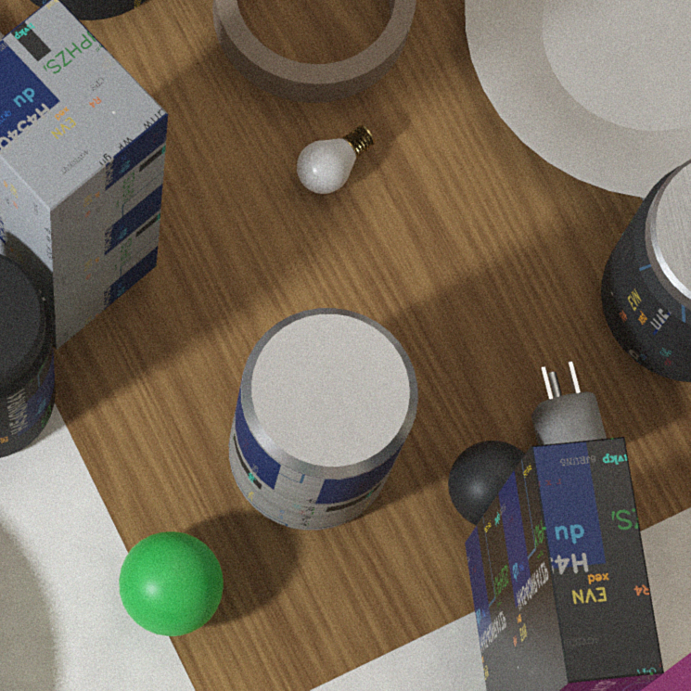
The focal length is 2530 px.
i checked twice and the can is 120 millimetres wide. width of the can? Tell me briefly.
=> The can measures 120 millimetres across.
